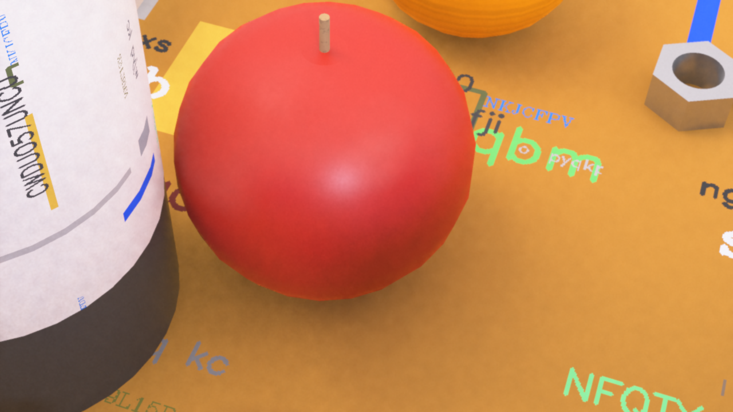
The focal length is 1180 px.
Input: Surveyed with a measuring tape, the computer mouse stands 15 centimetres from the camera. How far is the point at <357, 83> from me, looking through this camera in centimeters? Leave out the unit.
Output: 27.9
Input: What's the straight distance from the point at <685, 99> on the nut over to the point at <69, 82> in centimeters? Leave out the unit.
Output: 20.4
